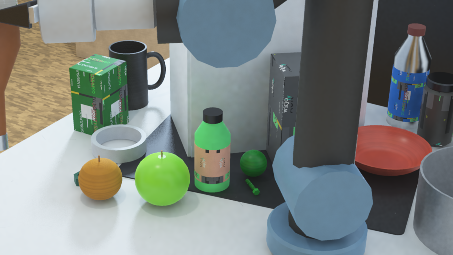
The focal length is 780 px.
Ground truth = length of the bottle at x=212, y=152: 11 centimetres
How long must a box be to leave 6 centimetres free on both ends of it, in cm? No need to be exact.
23 centimetres
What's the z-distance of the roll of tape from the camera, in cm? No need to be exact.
111 centimetres
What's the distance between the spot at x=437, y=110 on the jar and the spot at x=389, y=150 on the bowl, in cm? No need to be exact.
9 centimetres
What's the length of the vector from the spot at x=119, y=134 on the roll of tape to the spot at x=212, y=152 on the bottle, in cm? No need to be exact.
20 centimetres
